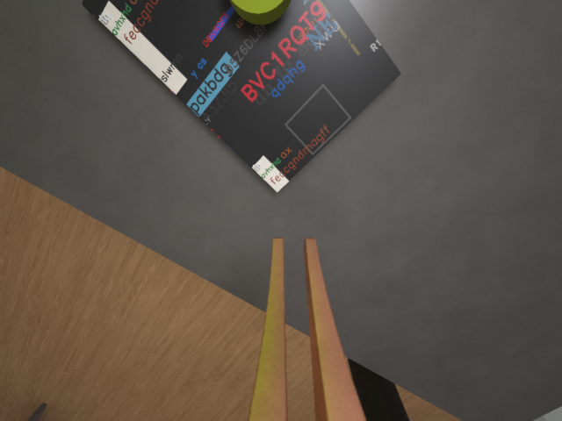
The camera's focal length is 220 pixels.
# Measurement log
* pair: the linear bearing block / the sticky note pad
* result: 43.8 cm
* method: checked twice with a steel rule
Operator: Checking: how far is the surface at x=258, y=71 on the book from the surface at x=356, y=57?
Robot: 7.7 cm
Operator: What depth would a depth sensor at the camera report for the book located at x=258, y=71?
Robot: 18.1 cm
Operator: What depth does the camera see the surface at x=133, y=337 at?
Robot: 128.9 cm
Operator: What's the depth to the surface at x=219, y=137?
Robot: 20.2 cm
